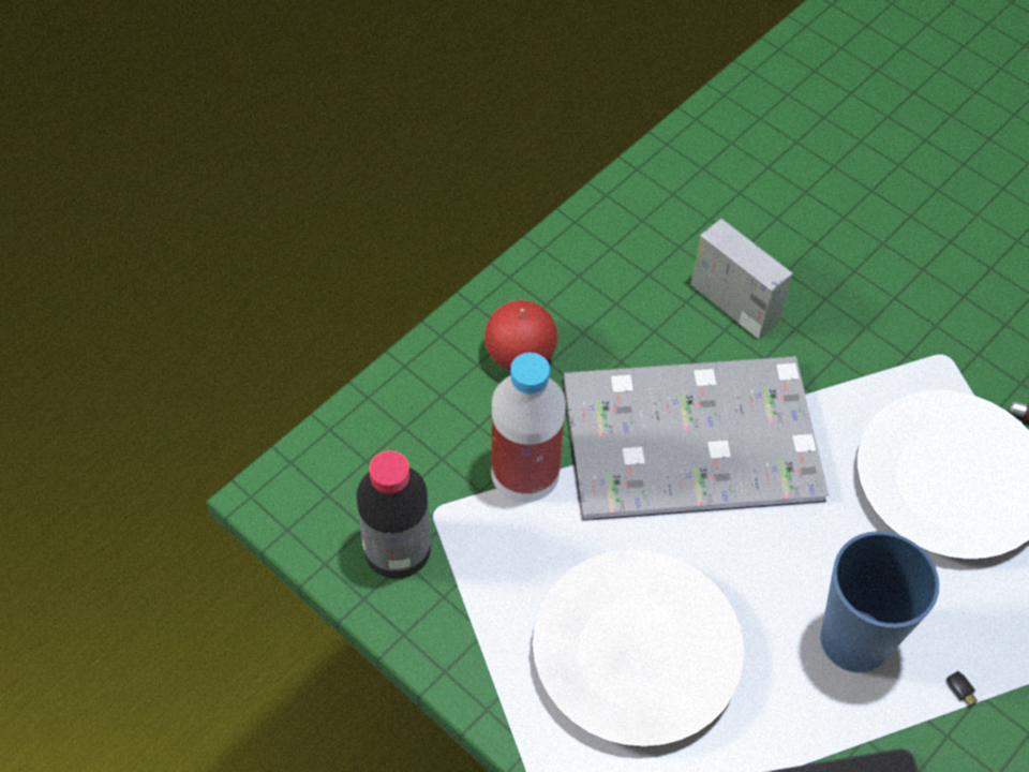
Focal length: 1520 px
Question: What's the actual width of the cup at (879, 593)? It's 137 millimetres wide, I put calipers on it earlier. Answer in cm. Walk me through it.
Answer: True size = 13.7 cm (given)
There's nothing to calculate: the width is 13.7 cm.
